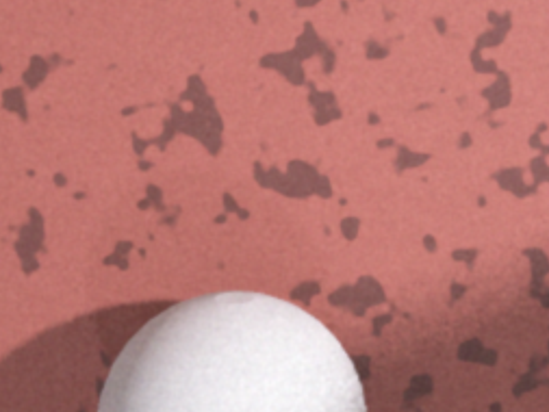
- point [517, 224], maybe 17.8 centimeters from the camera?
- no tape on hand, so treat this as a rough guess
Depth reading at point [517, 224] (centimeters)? 20.9 centimeters
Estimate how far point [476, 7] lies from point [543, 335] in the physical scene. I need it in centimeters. 7.1 centimeters
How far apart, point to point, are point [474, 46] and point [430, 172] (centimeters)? 2.7 centimeters
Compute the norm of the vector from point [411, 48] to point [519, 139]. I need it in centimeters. 2.9 centimeters
